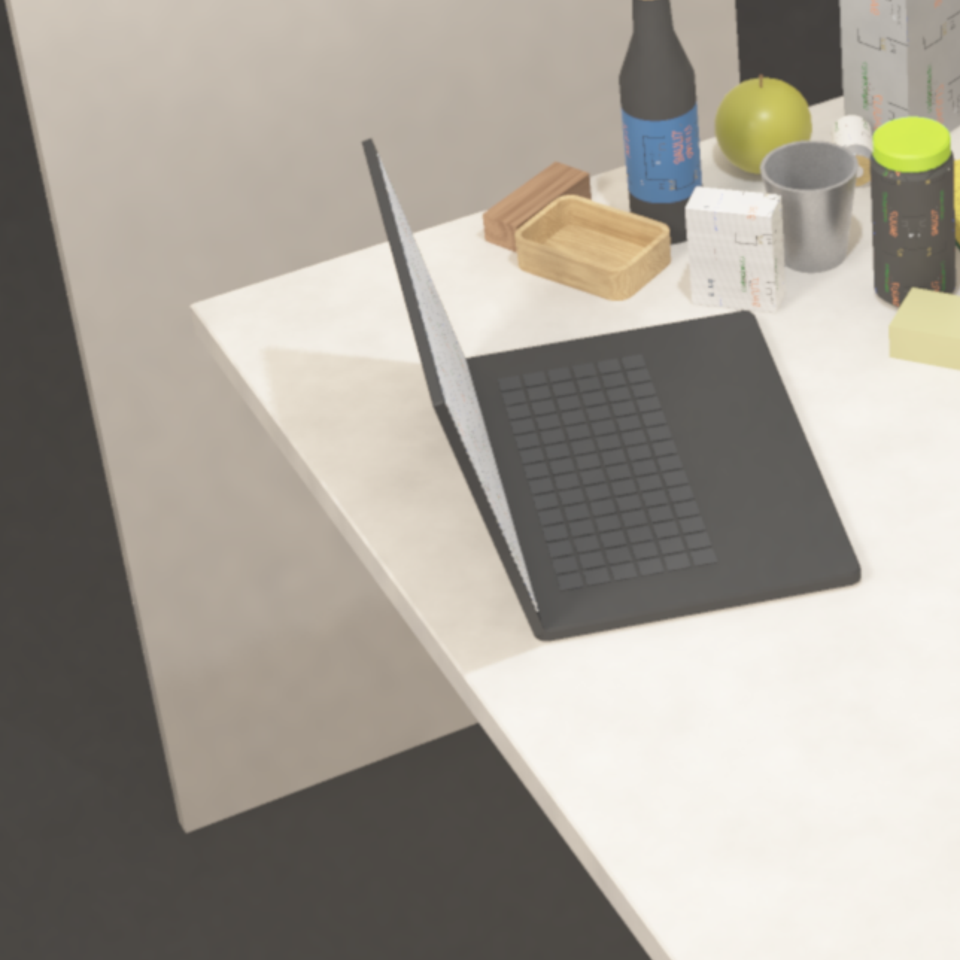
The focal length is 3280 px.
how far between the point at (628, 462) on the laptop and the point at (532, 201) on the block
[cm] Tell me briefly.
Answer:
Around 35 cm.
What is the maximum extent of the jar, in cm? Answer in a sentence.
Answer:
My estimate is 13 cm.
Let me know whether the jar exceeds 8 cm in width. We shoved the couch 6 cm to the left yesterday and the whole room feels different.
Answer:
No.
